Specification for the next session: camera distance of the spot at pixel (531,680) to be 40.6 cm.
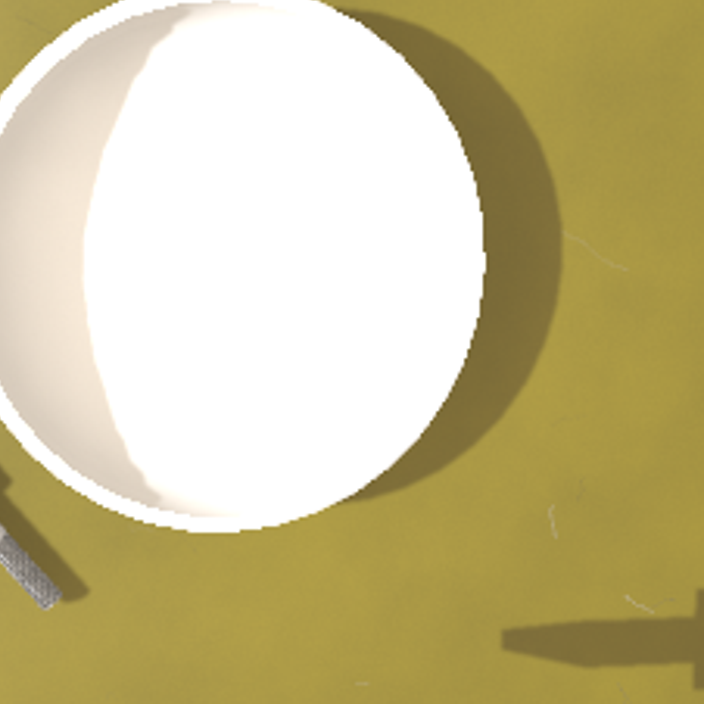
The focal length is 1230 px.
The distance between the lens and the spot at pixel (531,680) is 30.5 cm.
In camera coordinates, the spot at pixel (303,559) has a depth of 28.6 cm.
